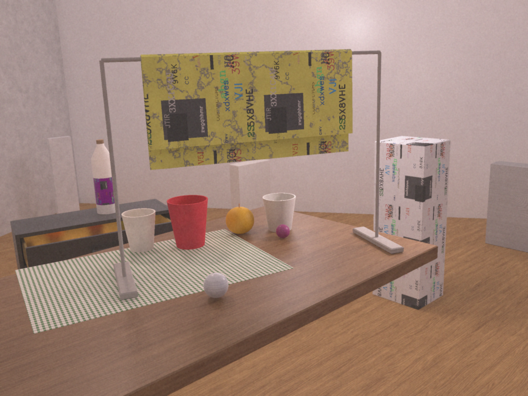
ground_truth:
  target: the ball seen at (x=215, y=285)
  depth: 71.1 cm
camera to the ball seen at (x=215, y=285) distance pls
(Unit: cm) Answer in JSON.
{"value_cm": 71.1}
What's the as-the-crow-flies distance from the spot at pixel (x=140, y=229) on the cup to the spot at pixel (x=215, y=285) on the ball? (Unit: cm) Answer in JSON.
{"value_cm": 25.8}
